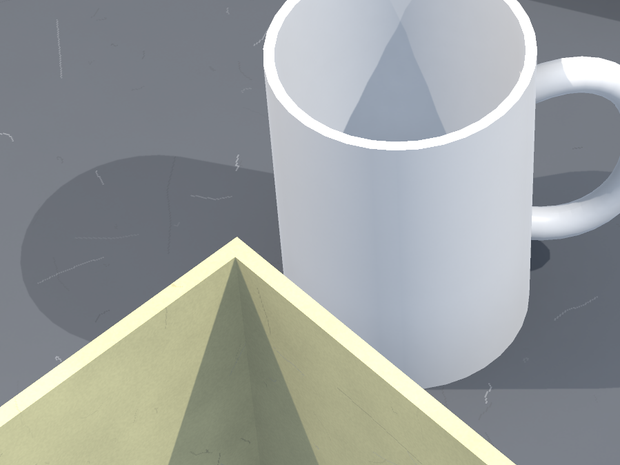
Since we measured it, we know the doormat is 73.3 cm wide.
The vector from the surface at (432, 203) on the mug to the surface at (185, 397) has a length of 8.9 cm.
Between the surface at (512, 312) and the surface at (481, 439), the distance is 16 cm.
